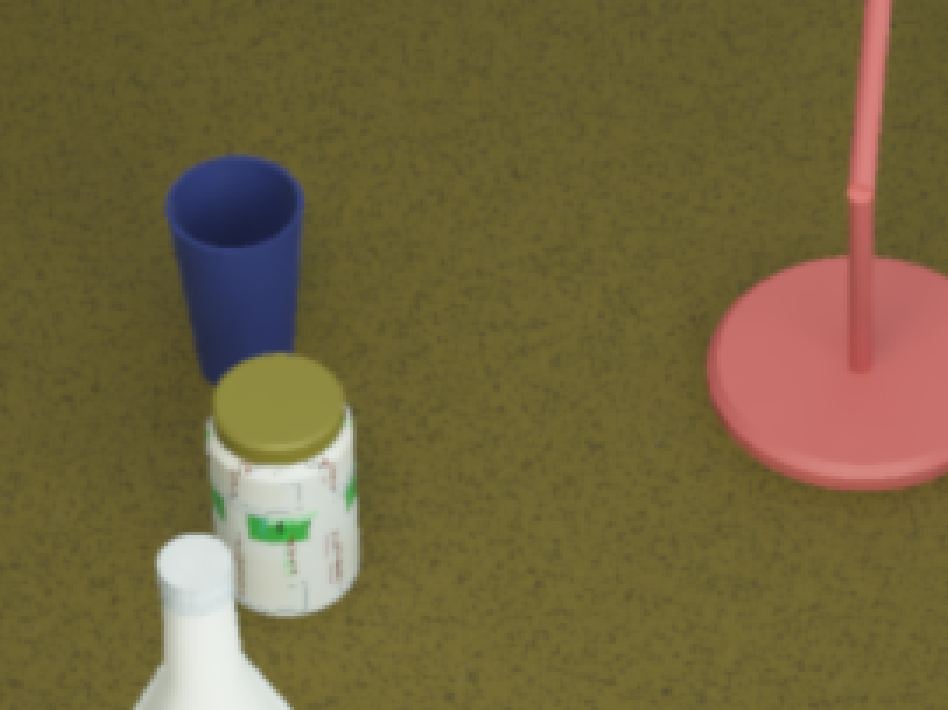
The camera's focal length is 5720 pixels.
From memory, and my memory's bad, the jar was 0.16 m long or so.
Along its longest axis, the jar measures 0.13 m.
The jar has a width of 0.06 m.
